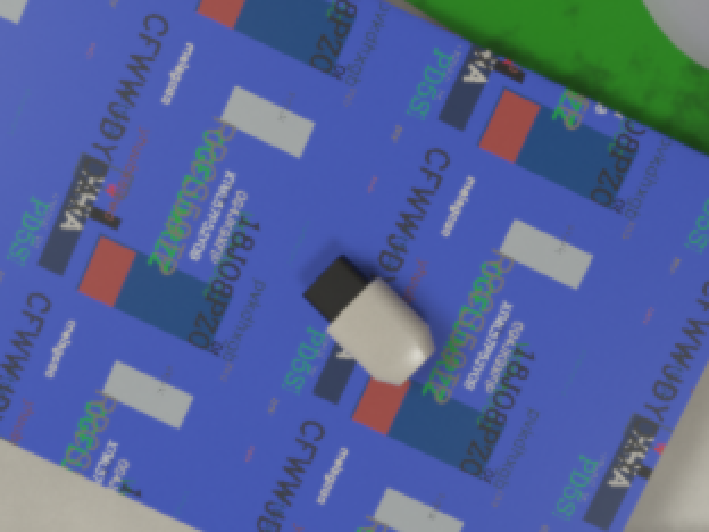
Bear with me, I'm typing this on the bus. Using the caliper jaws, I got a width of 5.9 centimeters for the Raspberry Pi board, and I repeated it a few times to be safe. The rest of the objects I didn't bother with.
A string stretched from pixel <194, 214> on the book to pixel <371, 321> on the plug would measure 5.9 centimeters.
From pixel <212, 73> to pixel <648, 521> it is 17.9 centimeters.
